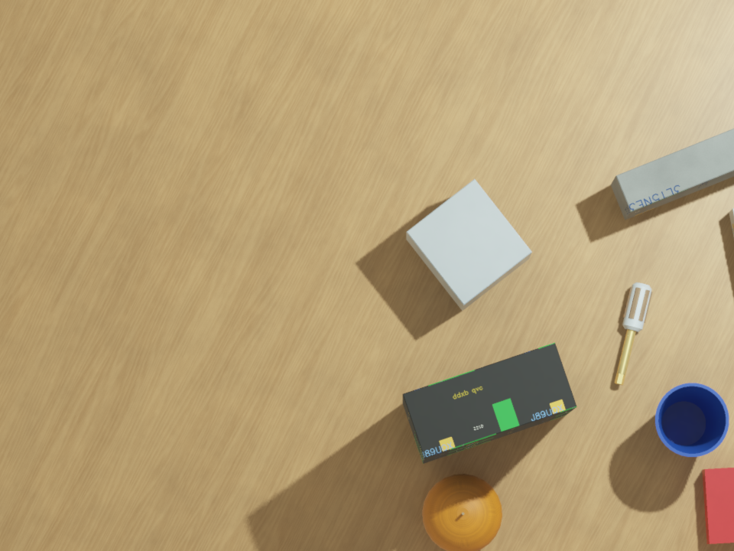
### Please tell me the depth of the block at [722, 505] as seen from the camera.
The camera is 3.3 m from the block at [722, 505].

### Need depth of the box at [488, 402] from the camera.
Close to 3.1 m.

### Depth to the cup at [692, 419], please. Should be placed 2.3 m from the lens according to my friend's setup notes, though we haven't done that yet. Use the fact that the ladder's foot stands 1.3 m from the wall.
3.3 m from the camera.

